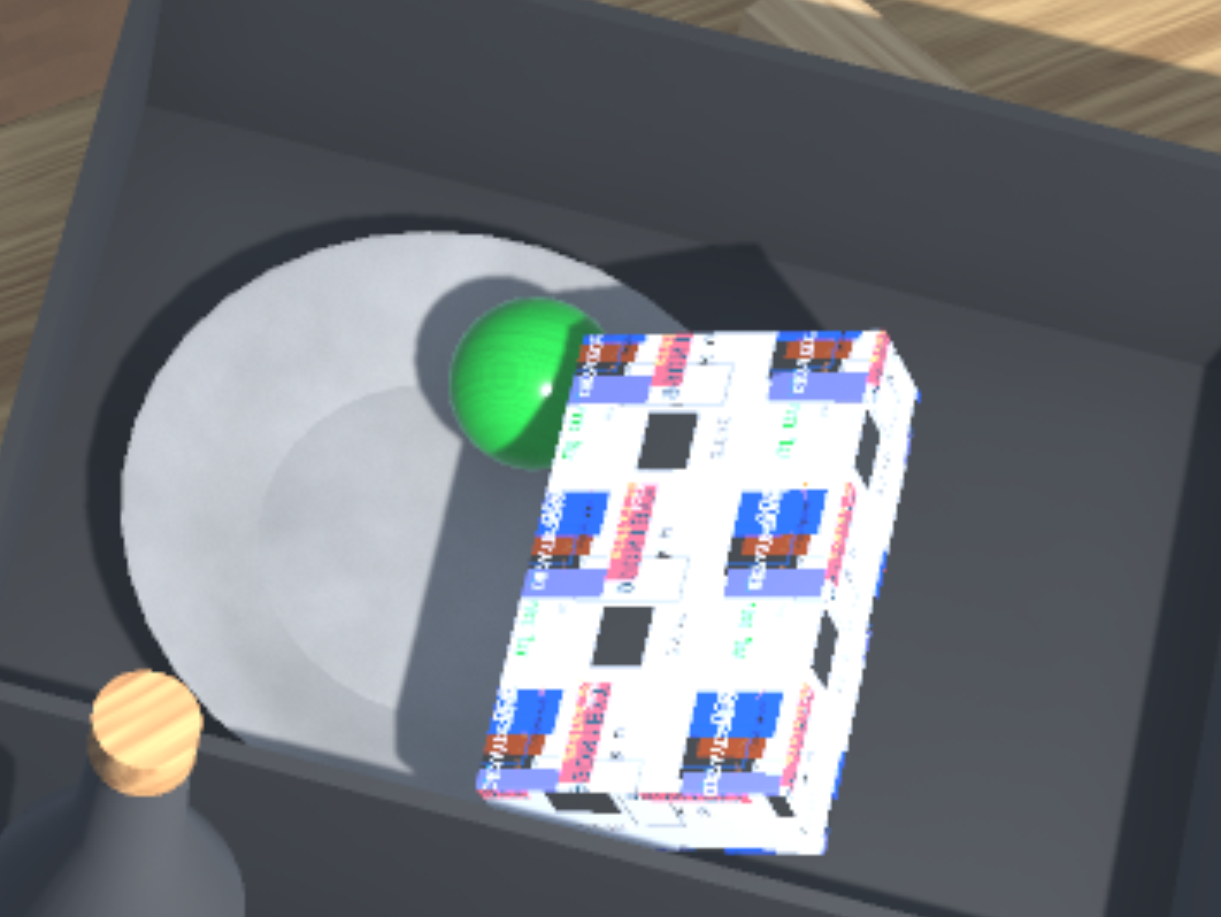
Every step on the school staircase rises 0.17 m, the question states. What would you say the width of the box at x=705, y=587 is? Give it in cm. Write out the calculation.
Depth ≈ 208.4 cm
Edge pixels: (535, 541), (875, 612)
Span in pixels = √((875 - 535)² + (612 - 541)²) = 347 px
Focal length ≈ 6650 px
Physical span = depth × span in pixels / focal length = 208.4 × 347 / 6650 = 10.9 cm
